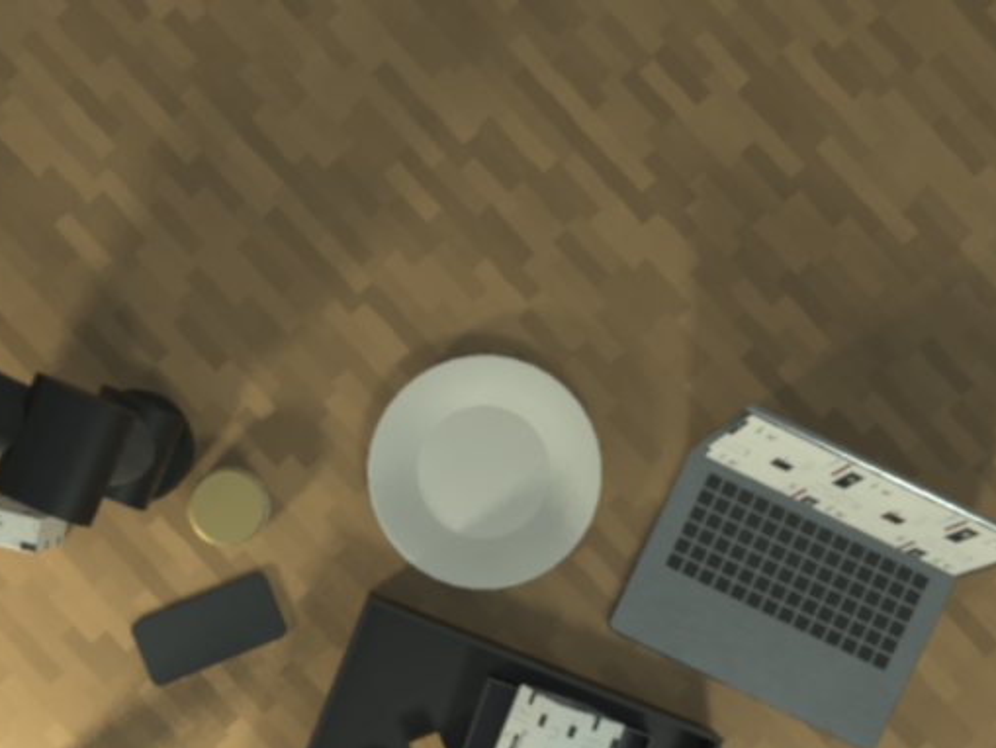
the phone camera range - 1.91 m.
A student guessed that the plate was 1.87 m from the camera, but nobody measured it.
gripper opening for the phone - 0.07 m.
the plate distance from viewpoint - 1.91 m.
